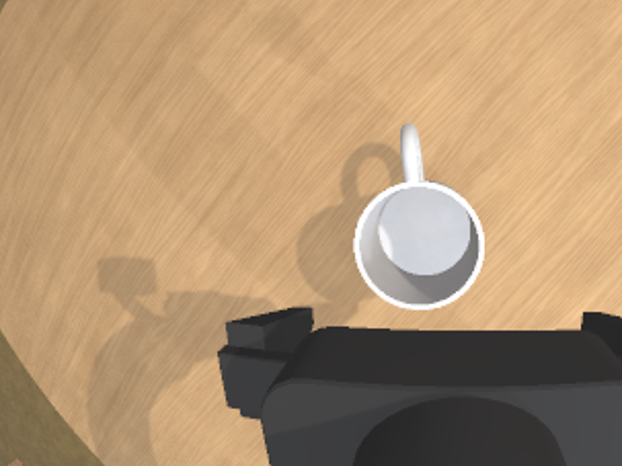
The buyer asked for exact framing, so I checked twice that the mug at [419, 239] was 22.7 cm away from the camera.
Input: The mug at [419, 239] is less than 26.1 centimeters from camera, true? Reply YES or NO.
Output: YES
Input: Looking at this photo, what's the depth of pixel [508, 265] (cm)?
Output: 21.7 centimeters
